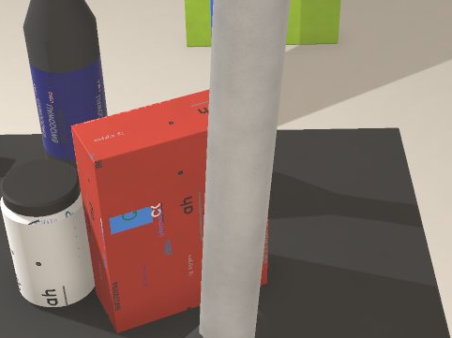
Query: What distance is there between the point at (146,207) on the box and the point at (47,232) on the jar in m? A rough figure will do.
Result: 0.1
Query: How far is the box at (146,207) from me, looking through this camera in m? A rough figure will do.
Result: 0.81
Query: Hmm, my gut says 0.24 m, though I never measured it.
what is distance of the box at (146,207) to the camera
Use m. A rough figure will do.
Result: 0.81
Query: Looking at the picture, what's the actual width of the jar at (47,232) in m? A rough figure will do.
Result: 0.07
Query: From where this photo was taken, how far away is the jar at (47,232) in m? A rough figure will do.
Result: 0.85
